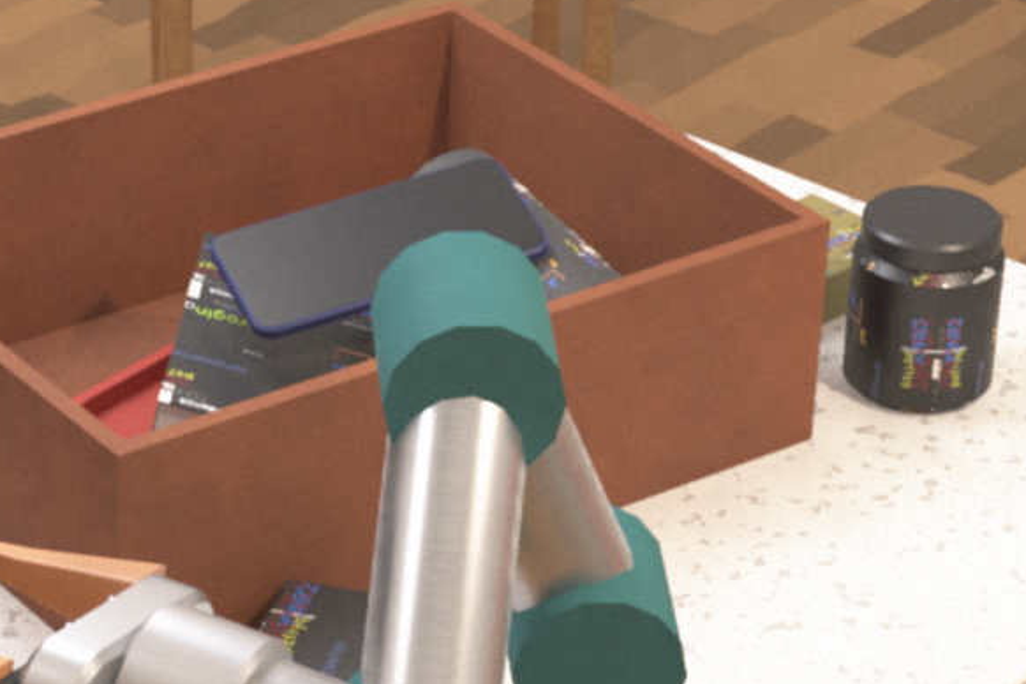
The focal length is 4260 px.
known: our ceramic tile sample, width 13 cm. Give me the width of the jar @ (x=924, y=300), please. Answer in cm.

That'd be about 7 cm.

